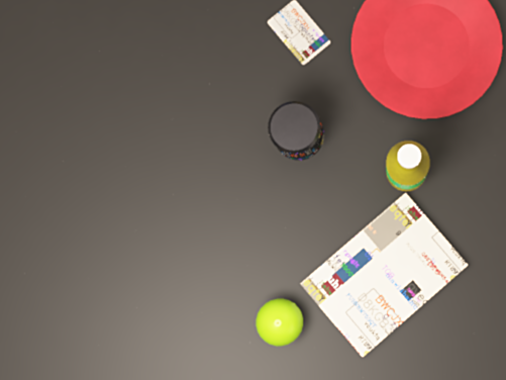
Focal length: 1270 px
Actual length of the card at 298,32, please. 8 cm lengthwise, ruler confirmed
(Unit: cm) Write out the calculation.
True size = 8.0 cm (given)
There's nothing to calculate: the length is 8.0 cm.
